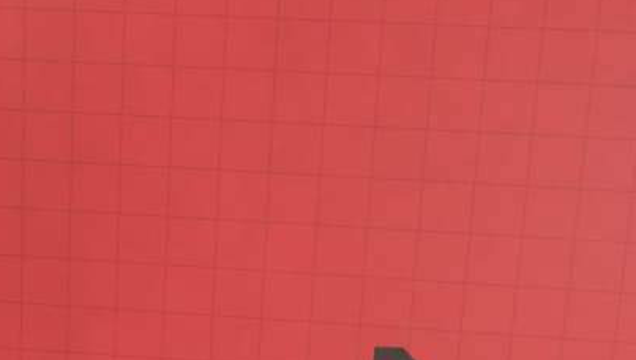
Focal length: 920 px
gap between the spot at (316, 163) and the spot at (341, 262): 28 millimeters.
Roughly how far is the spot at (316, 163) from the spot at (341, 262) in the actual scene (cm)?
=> 2.8
